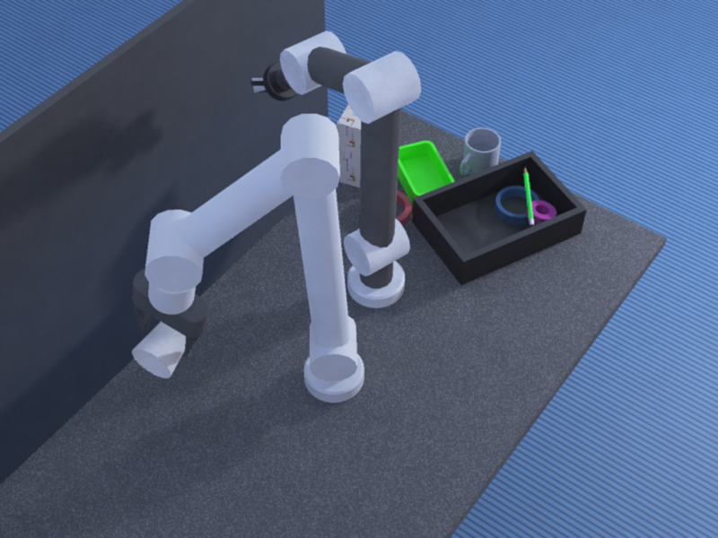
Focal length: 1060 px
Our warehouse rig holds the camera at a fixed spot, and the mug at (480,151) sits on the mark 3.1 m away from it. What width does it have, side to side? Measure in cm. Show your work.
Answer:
Depth = 310.0 cm, as given
Opposite edges: (464, 149), (498, 156)
Size in pixels = √((498 − 464)² + (156 − 149)²) = 35 px
Actual size = depth × size in pixels / focal length = 310.0 × 35 / 1060 = 10.2 cm
